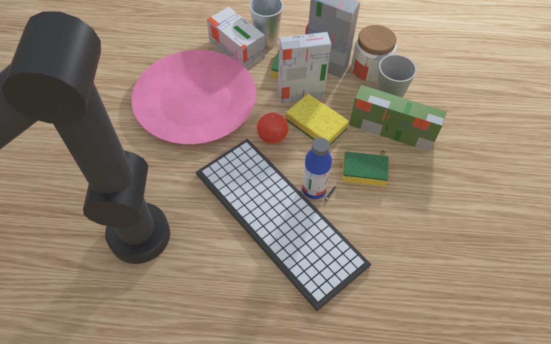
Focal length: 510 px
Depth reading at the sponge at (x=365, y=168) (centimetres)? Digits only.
99.9
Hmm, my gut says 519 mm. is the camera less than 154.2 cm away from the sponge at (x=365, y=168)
yes
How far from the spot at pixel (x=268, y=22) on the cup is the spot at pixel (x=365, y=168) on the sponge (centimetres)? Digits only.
40
